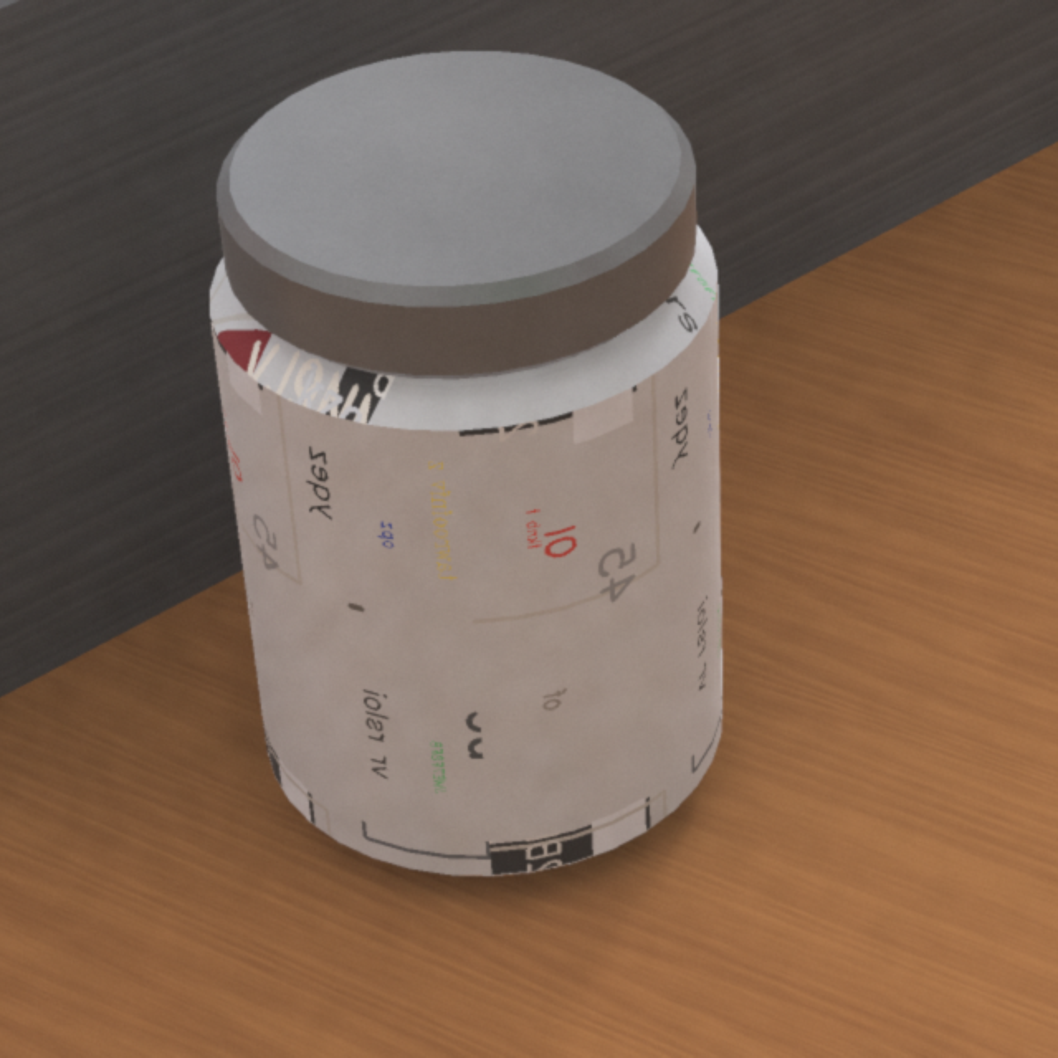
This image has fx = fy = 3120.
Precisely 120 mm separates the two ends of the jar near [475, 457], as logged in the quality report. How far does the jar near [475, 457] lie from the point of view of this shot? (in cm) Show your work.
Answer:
Actual size = 12.0 cm (your figure)
Endpoints: (461, 51), (470, 875)
Size in the image = sqrt((470 - 461)^2 + (875 - 51)^2) = 824 px
Distance from the camera = focal length * actual size / size in the image = 3120 * 12.0 / 824 = 45.4 cm
